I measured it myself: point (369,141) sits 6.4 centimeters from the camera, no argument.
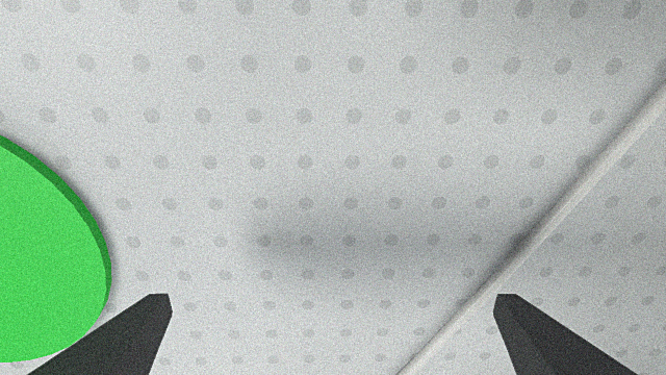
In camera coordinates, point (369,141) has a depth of 6.4 centimeters.
